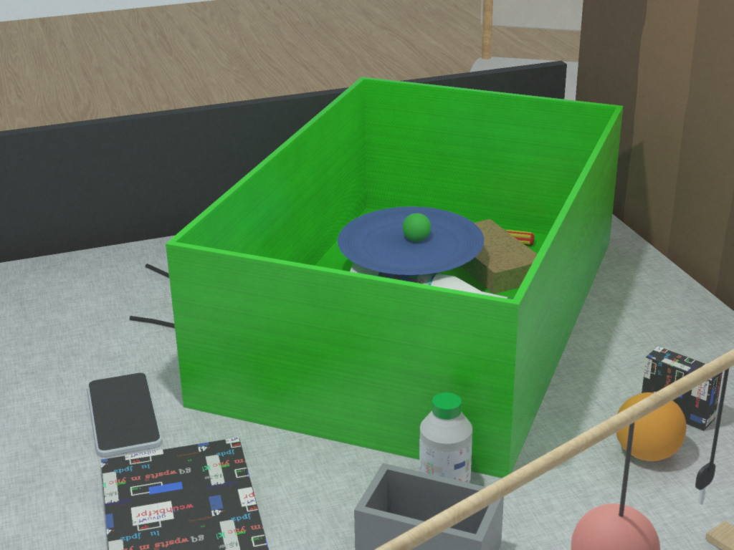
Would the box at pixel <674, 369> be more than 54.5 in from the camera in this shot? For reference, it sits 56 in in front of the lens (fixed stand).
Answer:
Yes
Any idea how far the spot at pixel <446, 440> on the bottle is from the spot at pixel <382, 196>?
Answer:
Straight-line distance, the spot at pixel <446, 440> on the bottle to the spot at pixel <382, 196>: 31.1 in.
